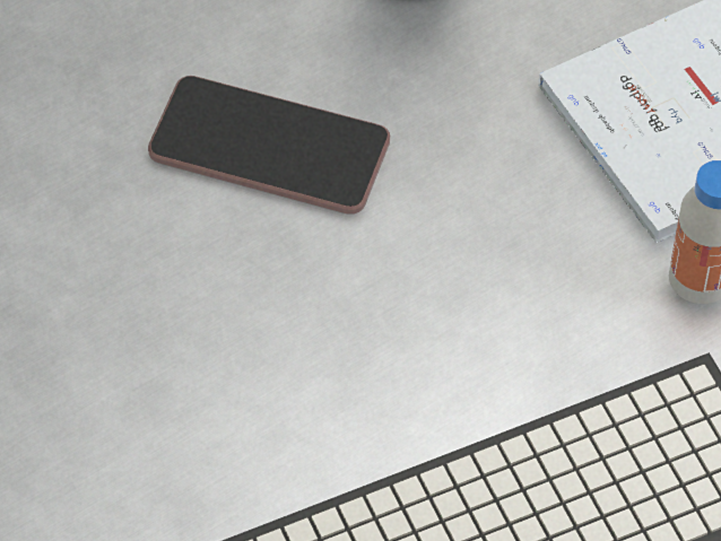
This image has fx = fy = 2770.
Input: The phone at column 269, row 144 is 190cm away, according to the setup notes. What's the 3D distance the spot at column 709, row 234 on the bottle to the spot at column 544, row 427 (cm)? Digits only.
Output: 16
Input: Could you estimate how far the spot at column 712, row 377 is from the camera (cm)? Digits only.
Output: 179
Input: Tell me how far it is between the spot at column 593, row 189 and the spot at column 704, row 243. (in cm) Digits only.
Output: 13
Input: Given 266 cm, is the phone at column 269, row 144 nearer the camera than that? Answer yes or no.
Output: Yes
